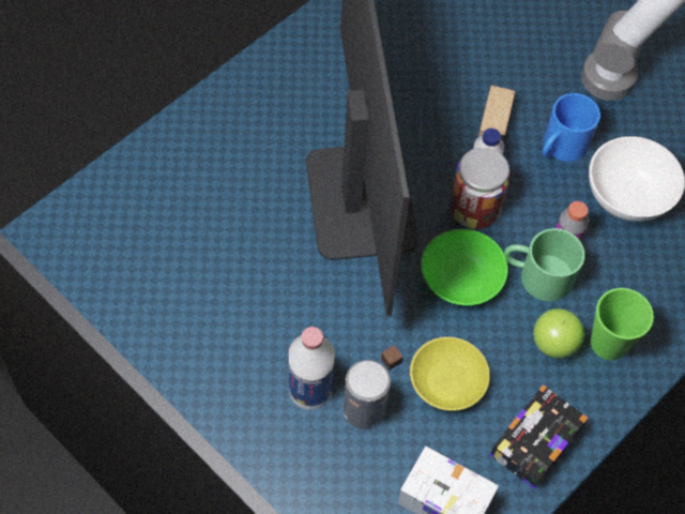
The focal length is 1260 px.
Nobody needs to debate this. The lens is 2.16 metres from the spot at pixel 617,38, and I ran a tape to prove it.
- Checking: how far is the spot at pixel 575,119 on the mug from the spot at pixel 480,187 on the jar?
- roughly 0.31 metres
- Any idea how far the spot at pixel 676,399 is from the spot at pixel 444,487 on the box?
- roughly 1.01 metres
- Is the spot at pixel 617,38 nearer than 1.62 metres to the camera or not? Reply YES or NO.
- NO
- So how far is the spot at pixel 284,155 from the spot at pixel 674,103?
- roughly 0.72 metres
